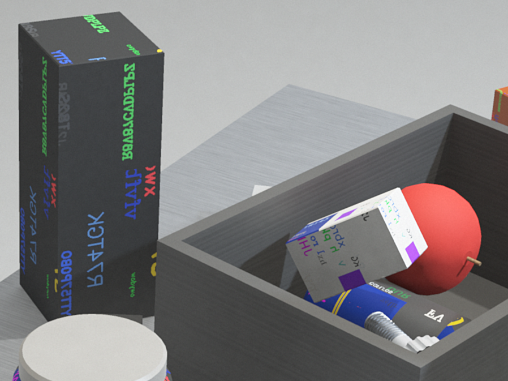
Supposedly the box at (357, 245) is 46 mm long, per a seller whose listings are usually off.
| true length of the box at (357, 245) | 80 mm. |
